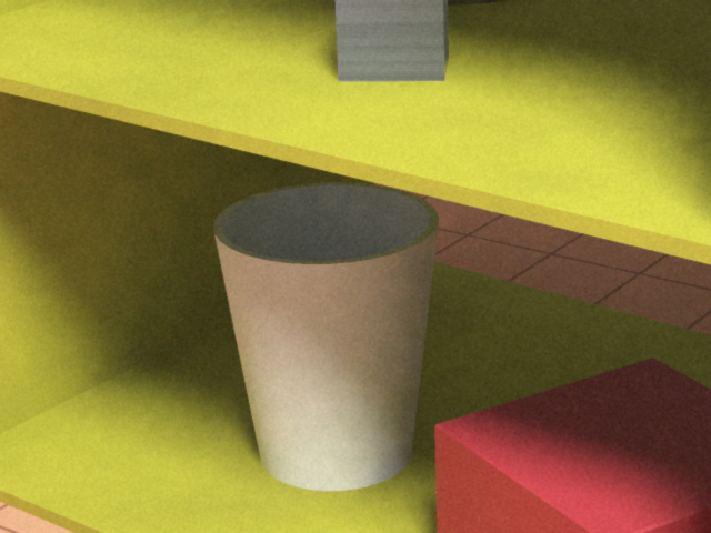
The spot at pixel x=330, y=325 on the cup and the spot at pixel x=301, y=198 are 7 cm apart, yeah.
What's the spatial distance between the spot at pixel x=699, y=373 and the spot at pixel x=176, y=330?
about 20.1 cm
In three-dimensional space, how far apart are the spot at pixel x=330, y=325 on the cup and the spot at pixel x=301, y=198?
7 cm
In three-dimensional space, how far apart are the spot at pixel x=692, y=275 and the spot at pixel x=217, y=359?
about 20.9 cm
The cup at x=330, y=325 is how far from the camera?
about 64.8 cm
